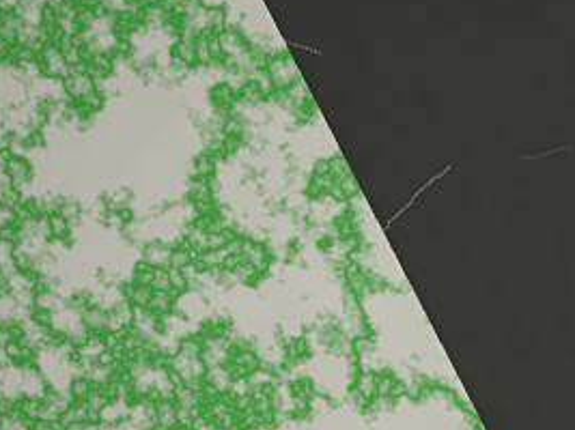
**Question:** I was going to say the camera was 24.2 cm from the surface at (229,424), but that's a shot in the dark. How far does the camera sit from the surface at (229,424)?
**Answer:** 20.2 cm.

